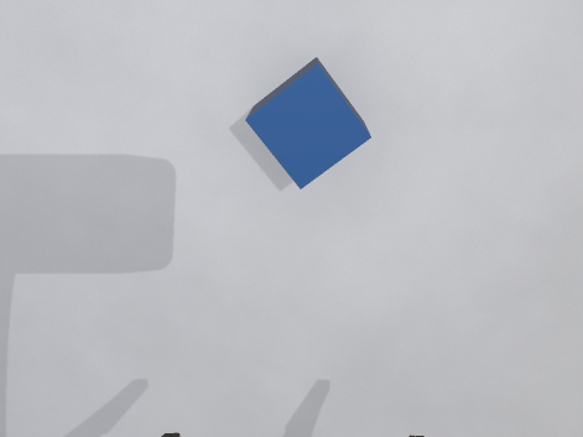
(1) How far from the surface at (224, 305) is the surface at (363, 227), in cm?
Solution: roughly 6.9 cm
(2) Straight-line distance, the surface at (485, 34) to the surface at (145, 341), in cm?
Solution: roughly 19.1 cm
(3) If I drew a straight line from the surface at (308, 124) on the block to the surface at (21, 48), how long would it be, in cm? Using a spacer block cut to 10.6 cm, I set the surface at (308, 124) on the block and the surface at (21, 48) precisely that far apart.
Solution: 10.6 cm
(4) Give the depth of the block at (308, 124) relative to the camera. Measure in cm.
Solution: roughly 19.2 cm
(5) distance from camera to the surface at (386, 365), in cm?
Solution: roughly 25.3 cm
